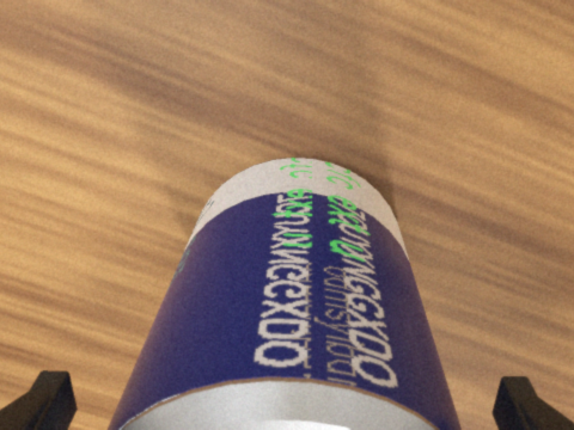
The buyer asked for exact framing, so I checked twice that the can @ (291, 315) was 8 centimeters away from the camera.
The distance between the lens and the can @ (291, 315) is 8 centimeters.
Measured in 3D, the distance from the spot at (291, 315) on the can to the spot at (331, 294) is 1 centimeter.
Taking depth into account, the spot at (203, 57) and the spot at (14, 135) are 6 centimeters apart.
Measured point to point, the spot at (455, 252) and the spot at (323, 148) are 5 centimeters apart.
